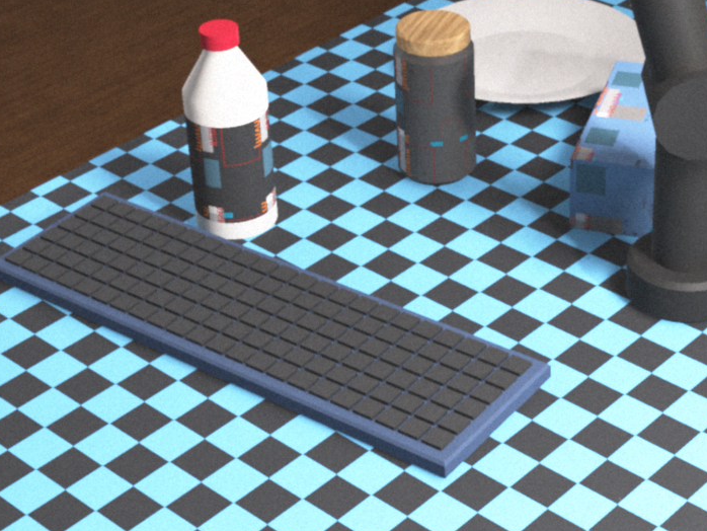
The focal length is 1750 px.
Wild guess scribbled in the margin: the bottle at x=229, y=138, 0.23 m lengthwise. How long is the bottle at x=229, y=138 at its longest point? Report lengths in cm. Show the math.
Distance ~ 137.7 cm
Endpoints: (217, 21), (240, 238)
Span in pixels = sqrt((240 - 217)**2 + (238 - 21)**2) = 218 px
Actual span = distance * span in pixels / focal length = 137.7 * 218 / 1750 = 17.2 cm
